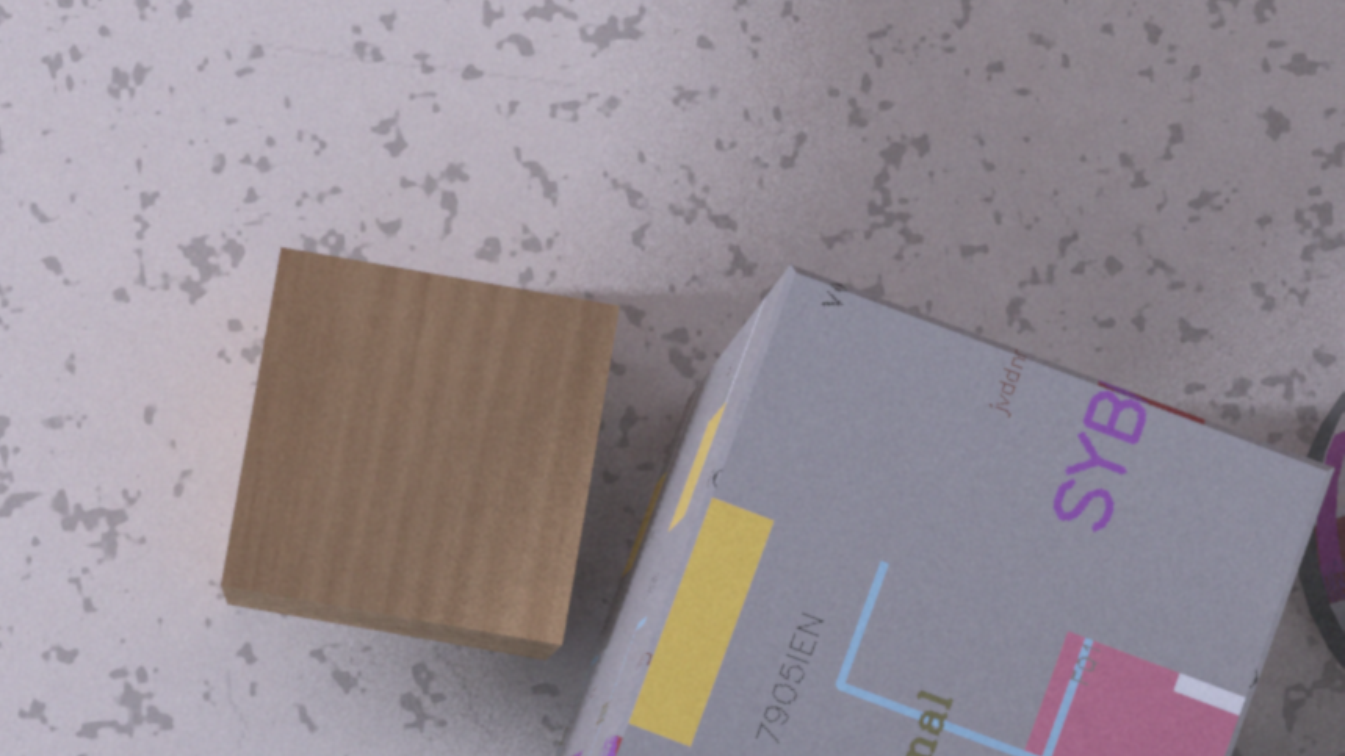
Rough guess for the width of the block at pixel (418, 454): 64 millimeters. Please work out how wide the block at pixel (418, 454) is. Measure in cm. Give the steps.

Depth: about 64.6 cm
Endpoints: (250, 424), (588, 484)
Size in pixels = sqrt((588 - 250)^2 + (484 - 424)^2) = 343 px
Focal length: about 4820 px
Actual size = depth * size in pixels / focal length = 64.6 * 343 / 4820 = 4.6 cm
